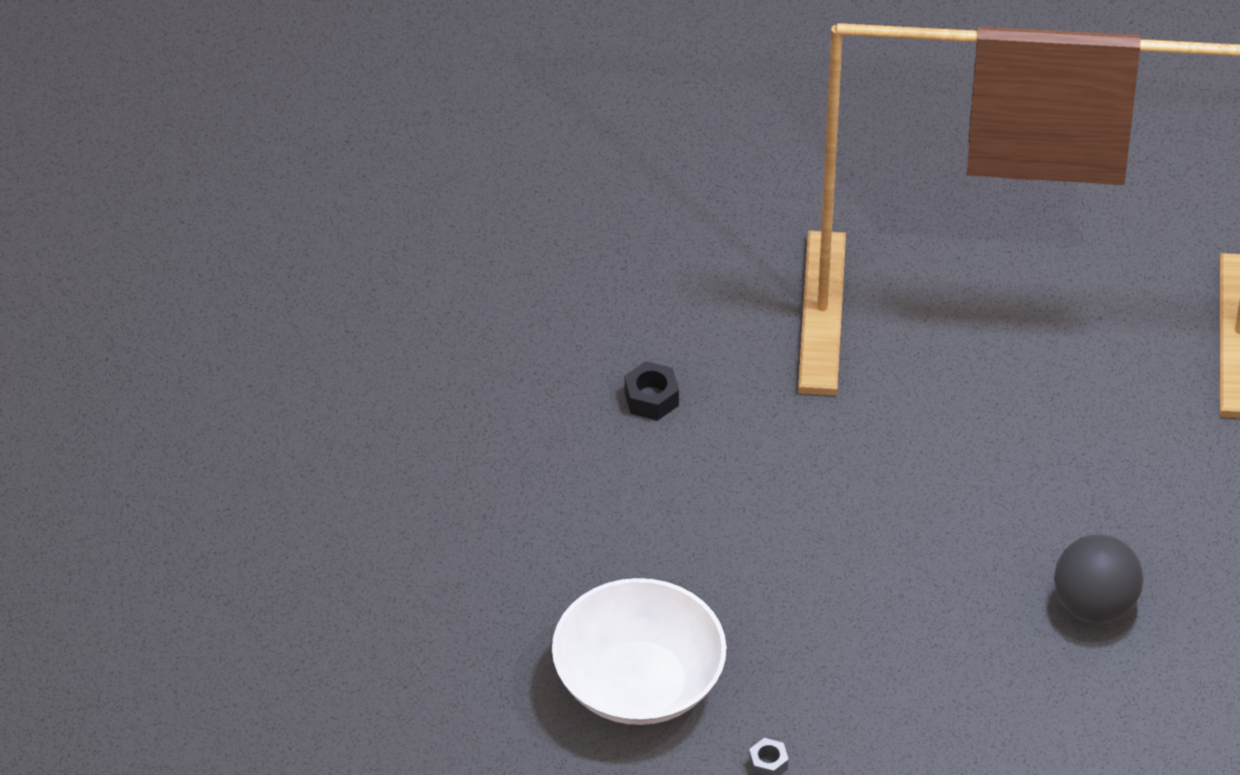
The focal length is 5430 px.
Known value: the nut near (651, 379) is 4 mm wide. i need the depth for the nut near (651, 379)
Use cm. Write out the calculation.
4 mm can't be right, so I'll go by the picture.
Physical size ≈ 4.2 cm
Endpoints: (624, 390), (678, 390)
Size in the image = 678 − 624 = 54 px
Depth = focal length × physical size ÷ size in the image = 5430 × 4.2 ÷ 54 = 422.3 cm
